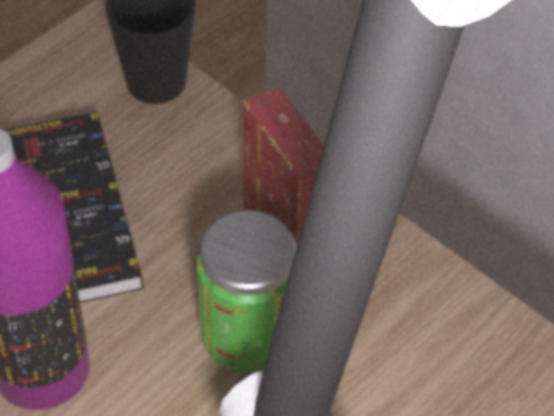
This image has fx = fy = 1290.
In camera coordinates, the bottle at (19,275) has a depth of 98 cm.
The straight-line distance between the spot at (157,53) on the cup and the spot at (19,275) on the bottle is 38.2 cm.
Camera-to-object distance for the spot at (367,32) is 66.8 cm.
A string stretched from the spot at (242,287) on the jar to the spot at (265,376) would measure 16.1 cm.
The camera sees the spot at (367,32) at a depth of 66.8 cm.
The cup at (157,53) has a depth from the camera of 129.4 cm.
